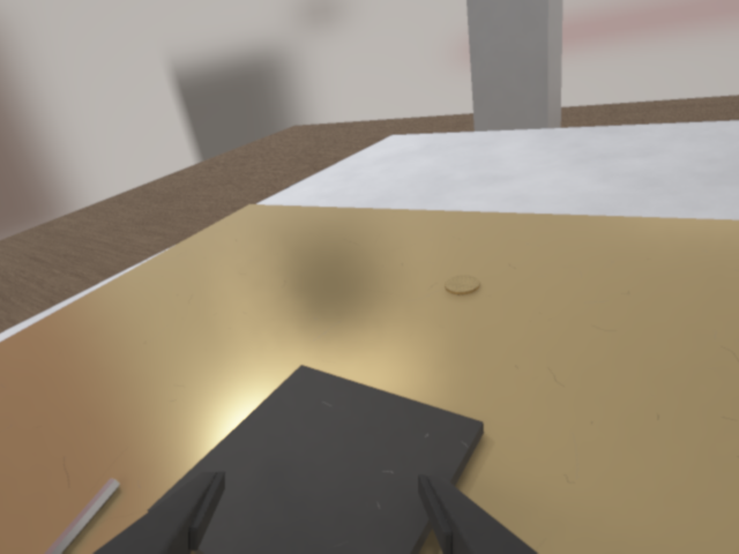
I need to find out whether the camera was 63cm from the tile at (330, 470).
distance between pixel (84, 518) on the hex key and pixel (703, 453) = 20.6cm.
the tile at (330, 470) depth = 16.5cm.
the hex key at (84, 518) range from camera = 16.2cm.
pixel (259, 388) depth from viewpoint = 21.8cm.
